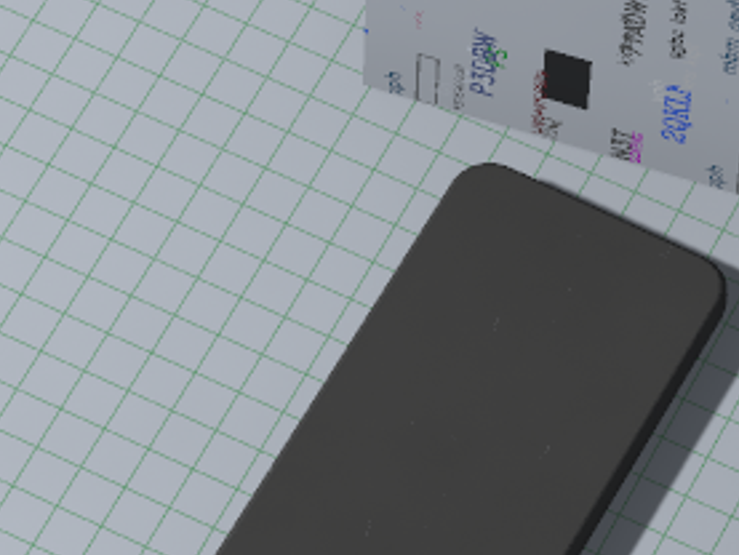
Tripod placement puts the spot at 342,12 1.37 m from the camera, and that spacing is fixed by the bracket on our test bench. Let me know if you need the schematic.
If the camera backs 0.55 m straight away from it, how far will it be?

1.92 m

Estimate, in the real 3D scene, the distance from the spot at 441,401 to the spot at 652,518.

around 0.05 m

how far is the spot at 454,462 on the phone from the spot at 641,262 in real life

around 0.07 m

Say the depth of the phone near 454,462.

around 1.3 m

